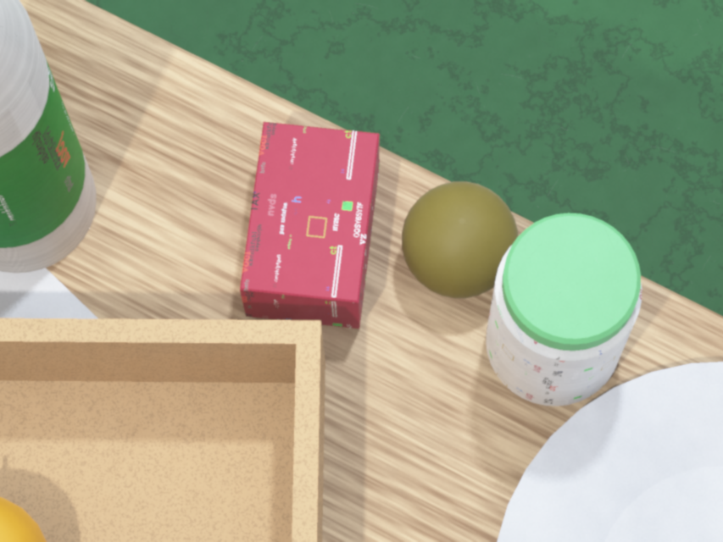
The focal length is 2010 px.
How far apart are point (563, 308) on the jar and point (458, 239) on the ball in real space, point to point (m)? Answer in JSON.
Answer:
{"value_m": 0.086}
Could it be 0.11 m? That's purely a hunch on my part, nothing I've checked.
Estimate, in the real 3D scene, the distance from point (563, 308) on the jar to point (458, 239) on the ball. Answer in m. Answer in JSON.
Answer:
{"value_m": 0.086}
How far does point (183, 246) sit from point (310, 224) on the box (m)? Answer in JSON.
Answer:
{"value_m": 0.08}
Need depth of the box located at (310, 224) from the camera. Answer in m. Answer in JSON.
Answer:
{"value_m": 0.957}
